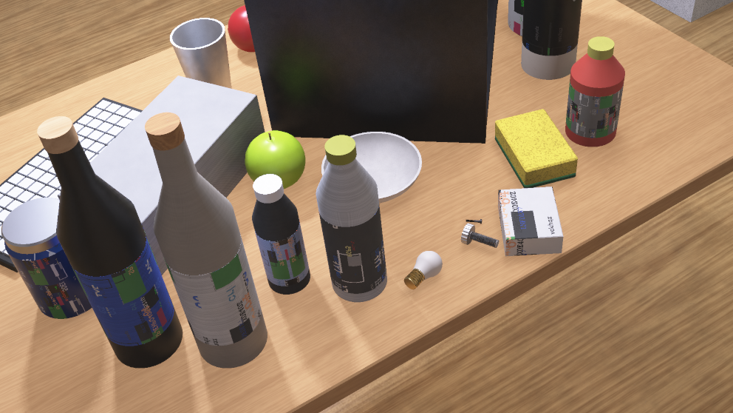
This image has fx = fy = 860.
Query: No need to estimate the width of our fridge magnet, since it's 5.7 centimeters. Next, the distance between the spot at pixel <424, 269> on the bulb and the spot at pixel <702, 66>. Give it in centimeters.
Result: 53.6
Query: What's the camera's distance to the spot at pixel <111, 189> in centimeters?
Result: 79.3
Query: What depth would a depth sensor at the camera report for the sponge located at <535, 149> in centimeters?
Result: 105.7
